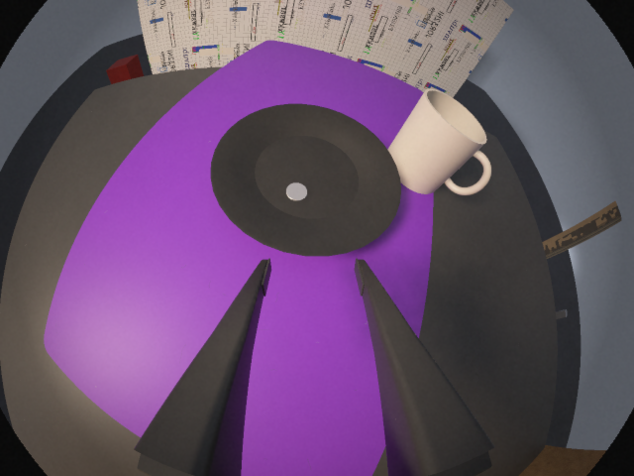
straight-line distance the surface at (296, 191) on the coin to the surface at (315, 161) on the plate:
48 mm
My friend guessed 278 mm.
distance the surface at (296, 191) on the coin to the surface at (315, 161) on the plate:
48 mm
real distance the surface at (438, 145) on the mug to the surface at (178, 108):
332 mm
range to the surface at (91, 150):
186 mm
